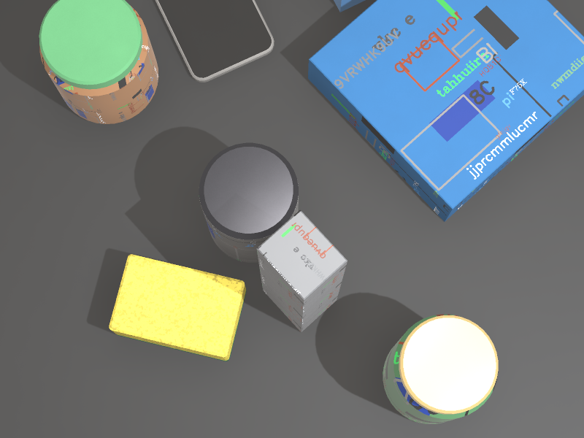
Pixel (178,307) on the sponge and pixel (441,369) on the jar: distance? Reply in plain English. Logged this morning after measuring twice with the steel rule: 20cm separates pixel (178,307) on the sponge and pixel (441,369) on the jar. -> That's given as 20cm.
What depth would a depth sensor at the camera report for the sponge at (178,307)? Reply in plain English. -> 85.7cm.
